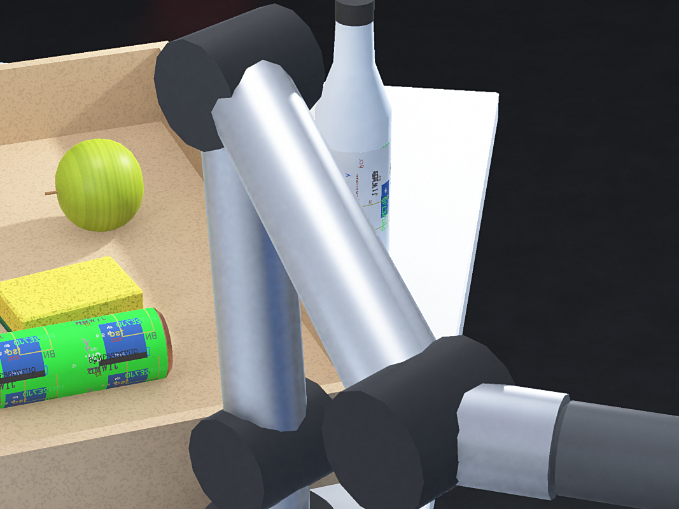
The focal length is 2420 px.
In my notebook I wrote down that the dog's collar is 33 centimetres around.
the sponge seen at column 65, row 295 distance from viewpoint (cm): 184
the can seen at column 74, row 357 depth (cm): 174
